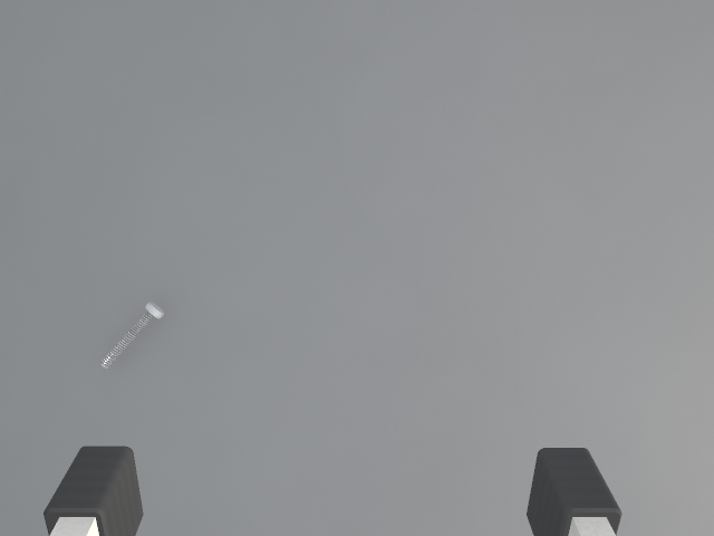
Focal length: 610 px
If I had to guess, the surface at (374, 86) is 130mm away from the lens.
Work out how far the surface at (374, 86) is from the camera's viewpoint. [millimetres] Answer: 189mm
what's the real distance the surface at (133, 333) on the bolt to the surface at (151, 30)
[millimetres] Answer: 93mm
